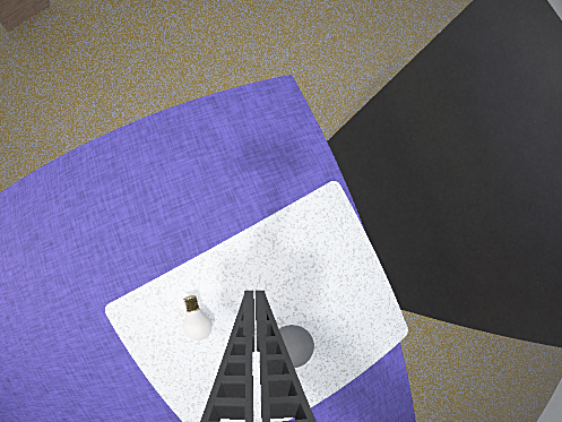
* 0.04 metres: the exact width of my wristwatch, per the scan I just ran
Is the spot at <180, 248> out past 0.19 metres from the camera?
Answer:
yes
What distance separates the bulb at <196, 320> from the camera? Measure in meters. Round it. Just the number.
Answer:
0.27
